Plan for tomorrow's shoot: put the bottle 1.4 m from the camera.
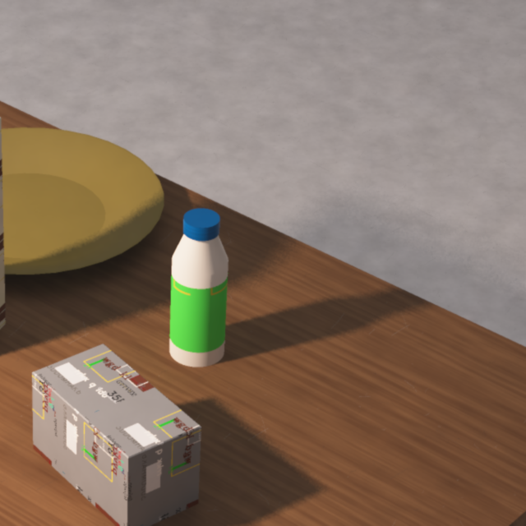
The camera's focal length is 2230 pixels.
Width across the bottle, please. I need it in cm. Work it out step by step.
Distance from the camera ≈ 184.9 cm
Endpoints: (171, 286), (226, 288)
Apparent size = √((226 - 171)² + (288 - 286)²) = 55 px
Physical size = distance from the camera · apparent size / focal length = 184.9 · 55 / 2230 = 4.6 cm
